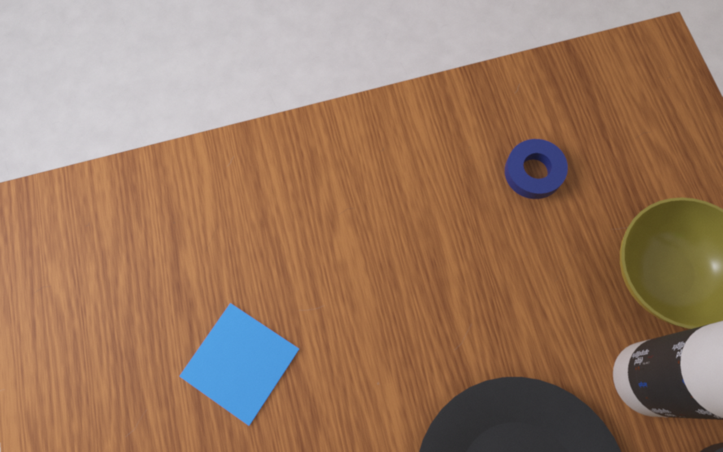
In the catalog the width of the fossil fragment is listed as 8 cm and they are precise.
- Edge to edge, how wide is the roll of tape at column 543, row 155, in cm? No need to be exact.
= 7
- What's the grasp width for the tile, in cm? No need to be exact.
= 9
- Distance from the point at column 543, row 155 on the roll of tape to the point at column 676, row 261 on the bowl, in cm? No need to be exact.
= 18
